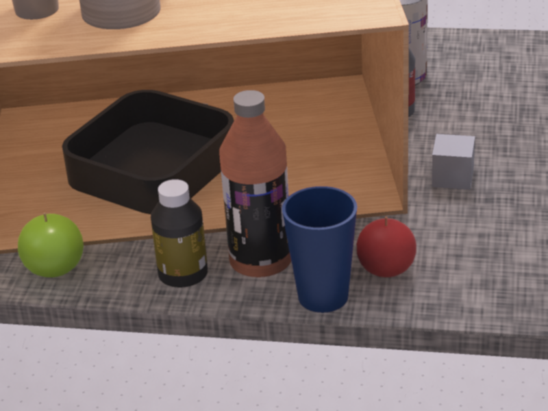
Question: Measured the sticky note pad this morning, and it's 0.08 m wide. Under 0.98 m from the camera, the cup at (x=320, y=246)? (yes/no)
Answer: no

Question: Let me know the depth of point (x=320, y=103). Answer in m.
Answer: approx. 1.66 m

